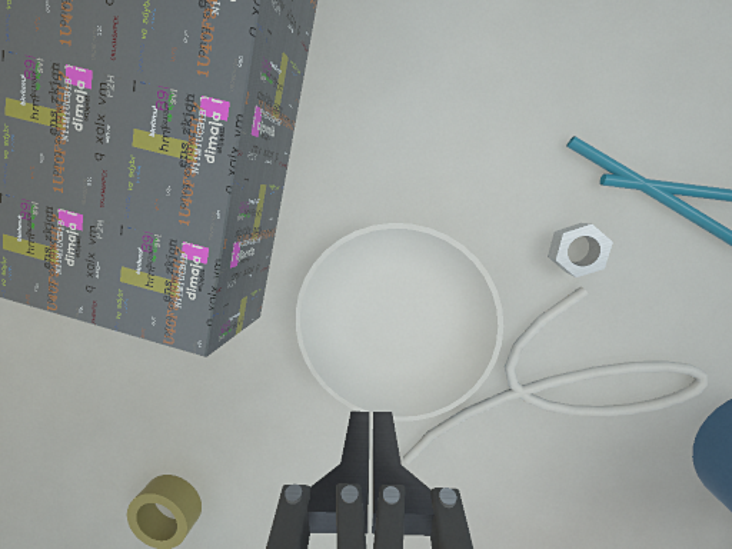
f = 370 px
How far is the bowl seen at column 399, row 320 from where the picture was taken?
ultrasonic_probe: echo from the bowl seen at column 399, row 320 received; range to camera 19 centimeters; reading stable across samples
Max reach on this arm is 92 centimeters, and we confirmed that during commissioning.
19 centimeters

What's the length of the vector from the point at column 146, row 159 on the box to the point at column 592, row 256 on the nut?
~19 centimeters

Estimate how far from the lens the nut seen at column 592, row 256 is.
~16.9 centimeters

